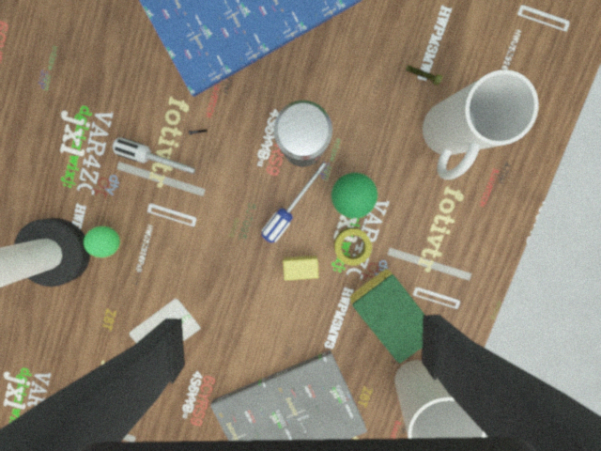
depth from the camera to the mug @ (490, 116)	39 cm
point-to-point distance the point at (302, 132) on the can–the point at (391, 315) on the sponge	26 cm
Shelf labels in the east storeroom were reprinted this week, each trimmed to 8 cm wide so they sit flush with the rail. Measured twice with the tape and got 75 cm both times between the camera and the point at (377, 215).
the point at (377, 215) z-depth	75 cm
